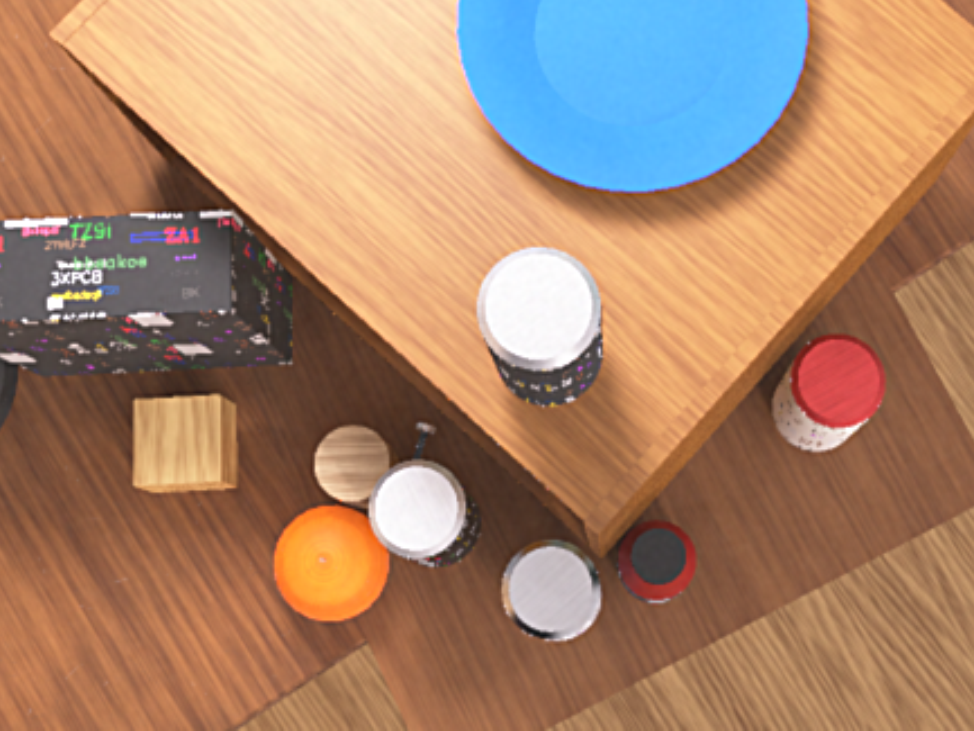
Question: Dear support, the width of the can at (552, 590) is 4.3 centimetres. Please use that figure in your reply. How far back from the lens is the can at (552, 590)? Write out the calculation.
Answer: Actual size ≈ 4.3 cm (from the question)
Edge pixels: (502, 590), (599, 590)
Apparent size = 599 − 502 = 97 px
Focal length ≈ 1930 px
Distance = focal length × actual size / apparent size = 1930 × 4.3 / 97 = 85.6 cm
